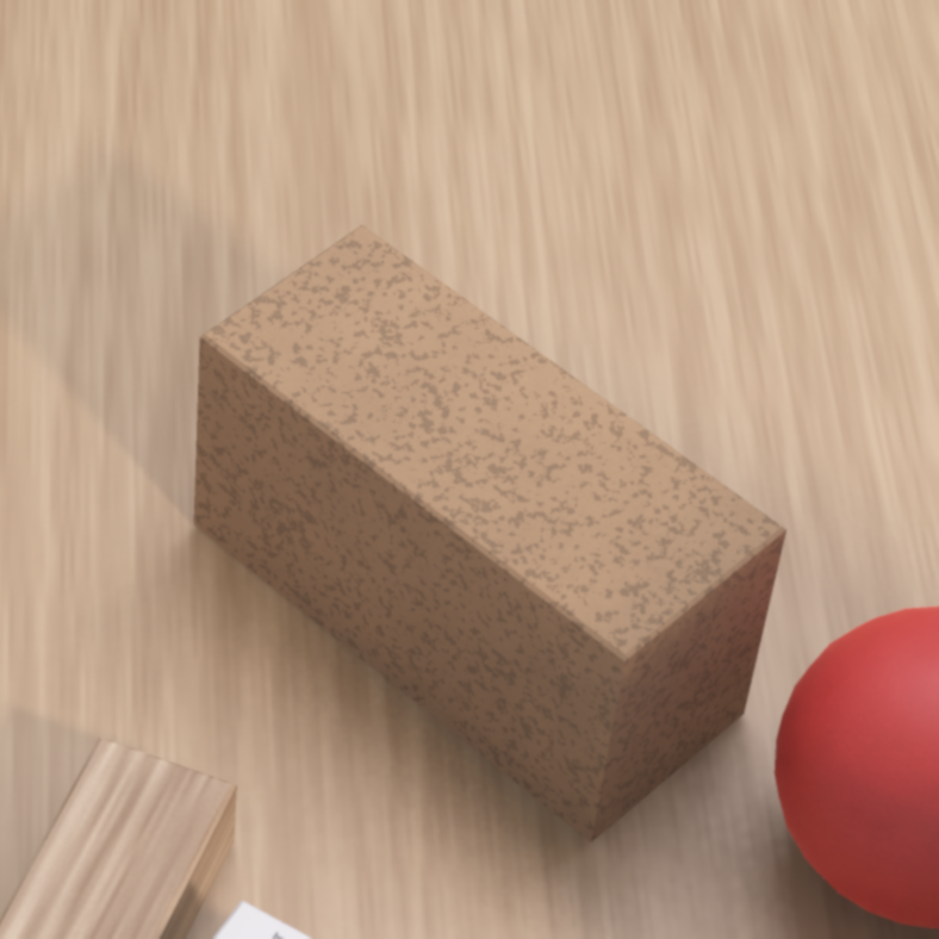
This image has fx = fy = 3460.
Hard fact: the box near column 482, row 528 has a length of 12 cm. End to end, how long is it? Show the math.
Physical size = 12.0 cm (from the question)
So the length is 12.0 cm.
